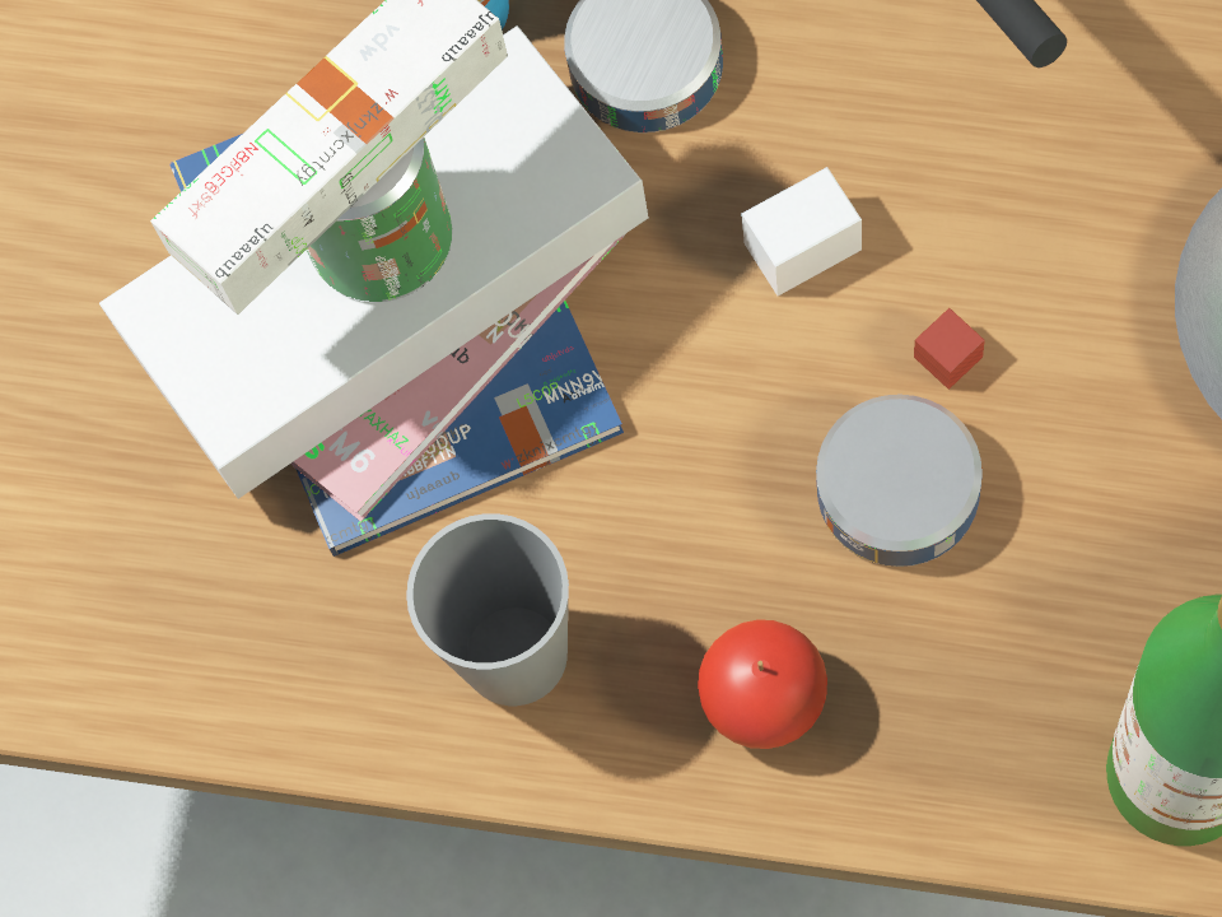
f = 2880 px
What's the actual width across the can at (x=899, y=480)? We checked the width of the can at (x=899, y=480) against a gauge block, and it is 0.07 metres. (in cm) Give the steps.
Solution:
True span ≈ 7.0 cm (as stated)
No estimate is needed, so the answer is 7.0 cm.
